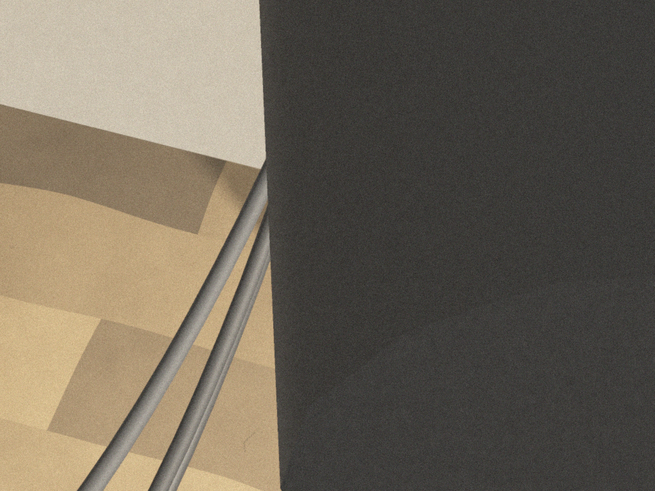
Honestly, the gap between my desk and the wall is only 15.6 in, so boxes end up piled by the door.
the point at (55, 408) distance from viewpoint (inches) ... 35.2
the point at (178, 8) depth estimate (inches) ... 82.2
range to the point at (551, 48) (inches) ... 10.5
